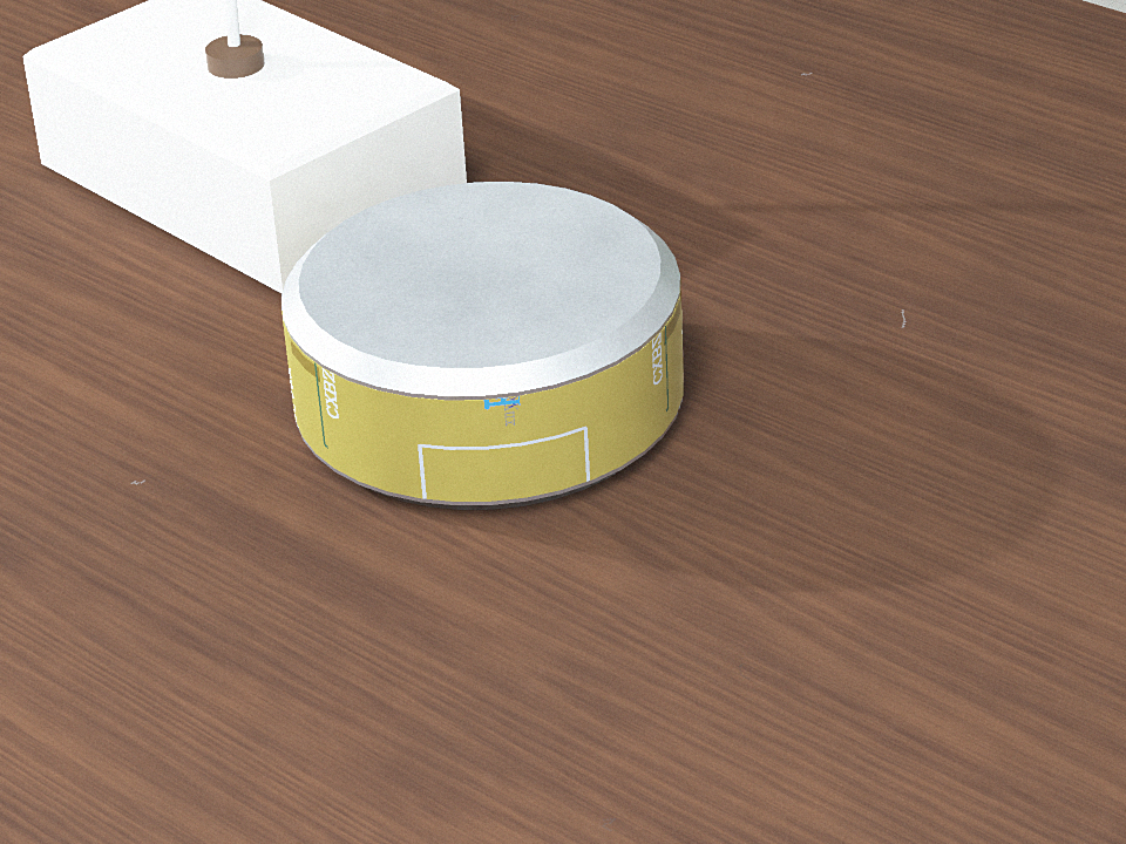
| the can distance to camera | 57 cm |
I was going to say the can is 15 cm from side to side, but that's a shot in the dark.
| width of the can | 8 cm |
